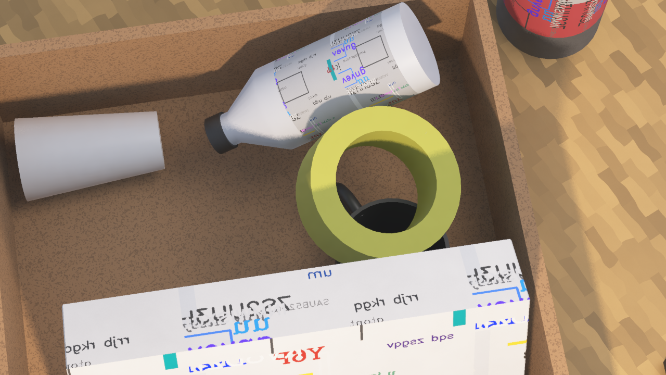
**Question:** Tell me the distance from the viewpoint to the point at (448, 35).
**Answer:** Measured from the camera, the point at (448, 35) is 138 cm away.

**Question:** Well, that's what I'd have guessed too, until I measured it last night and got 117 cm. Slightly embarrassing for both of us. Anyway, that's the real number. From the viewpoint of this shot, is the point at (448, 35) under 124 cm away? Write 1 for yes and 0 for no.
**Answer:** 1

